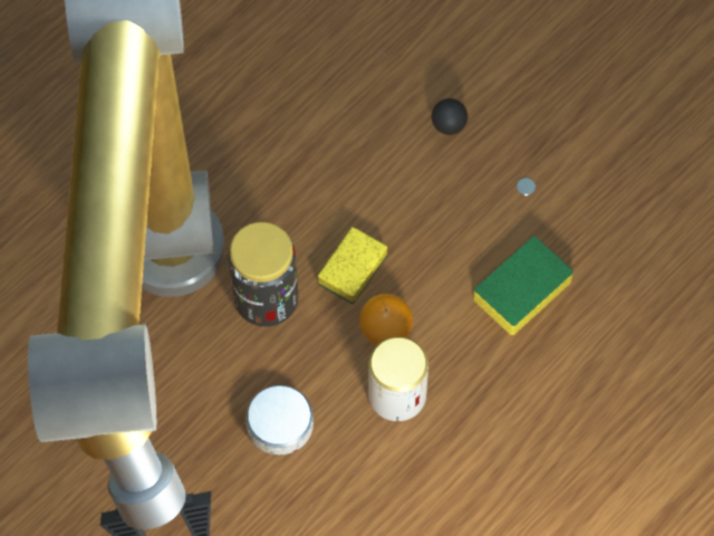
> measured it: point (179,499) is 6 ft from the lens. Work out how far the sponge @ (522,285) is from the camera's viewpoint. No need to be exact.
Around 7 ft.
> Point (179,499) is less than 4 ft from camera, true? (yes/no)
No.
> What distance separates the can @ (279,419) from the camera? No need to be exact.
Around 7 ft.
